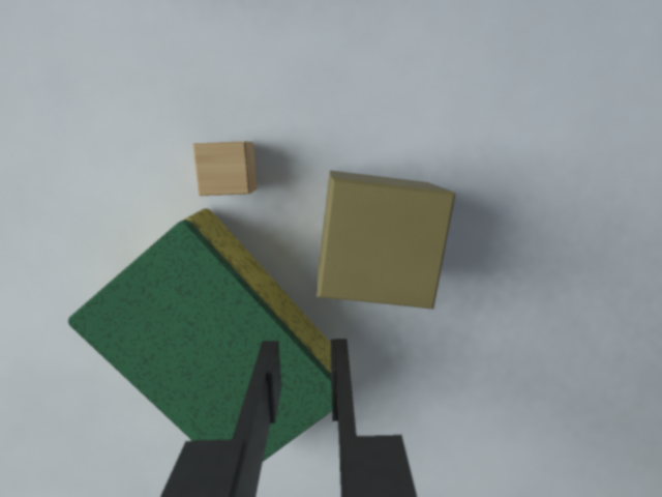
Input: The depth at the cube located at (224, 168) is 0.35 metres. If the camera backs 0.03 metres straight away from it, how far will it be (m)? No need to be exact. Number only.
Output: 0.38
